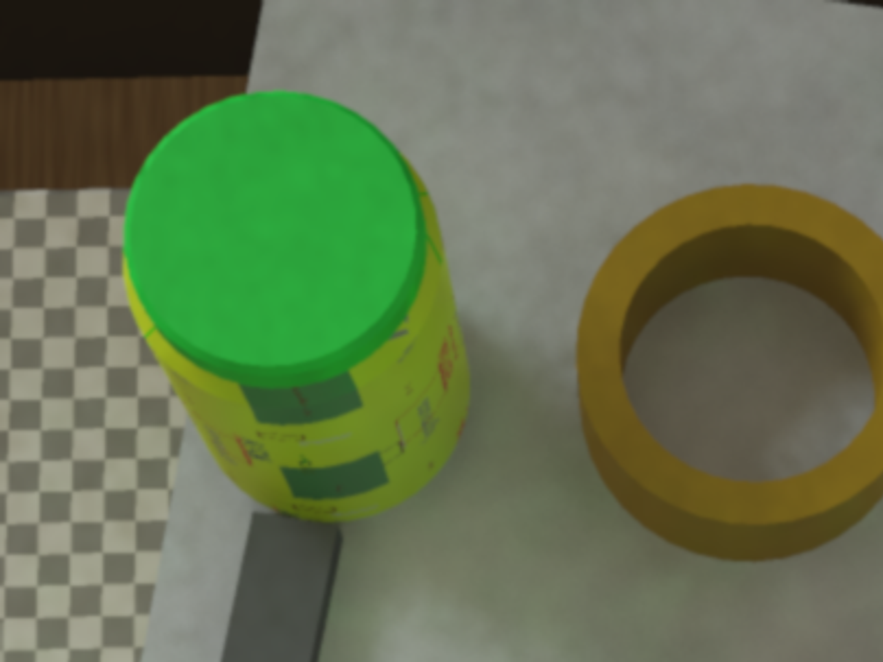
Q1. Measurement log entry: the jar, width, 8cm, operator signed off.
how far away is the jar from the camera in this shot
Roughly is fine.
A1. About 74cm.

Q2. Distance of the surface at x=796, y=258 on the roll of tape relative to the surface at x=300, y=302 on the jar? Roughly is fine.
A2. About 19cm.

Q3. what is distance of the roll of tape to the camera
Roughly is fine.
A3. About 88cm.

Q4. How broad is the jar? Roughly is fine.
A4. 8cm.

